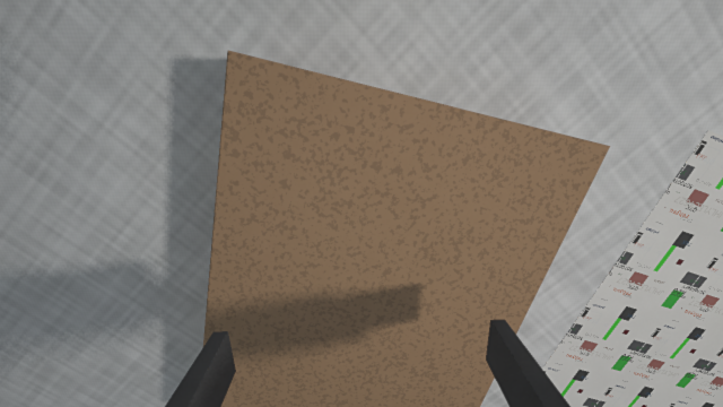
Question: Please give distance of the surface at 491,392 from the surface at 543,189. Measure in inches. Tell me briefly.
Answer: Roughly 7.9 inches.

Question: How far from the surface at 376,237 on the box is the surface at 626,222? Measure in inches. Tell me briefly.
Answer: Looks like 7 inches.

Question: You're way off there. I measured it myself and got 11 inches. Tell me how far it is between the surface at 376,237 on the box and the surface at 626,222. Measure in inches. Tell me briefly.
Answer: It comes to 11 inches.

